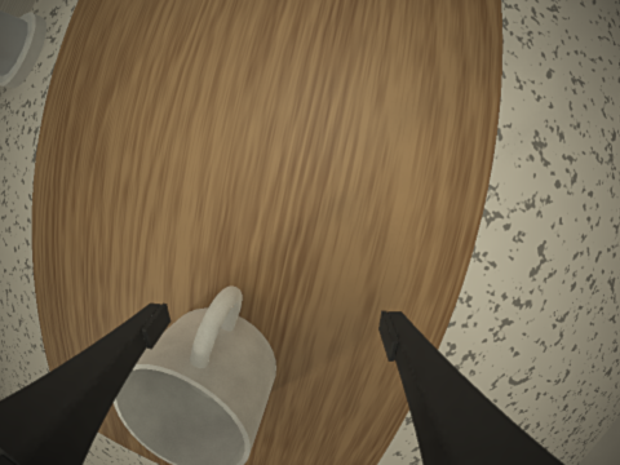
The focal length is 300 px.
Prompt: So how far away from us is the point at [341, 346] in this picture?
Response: 19.5 centimeters

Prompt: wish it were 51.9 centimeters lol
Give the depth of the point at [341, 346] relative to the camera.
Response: 19.5 centimeters

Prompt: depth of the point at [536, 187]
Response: 16.7 centimeters

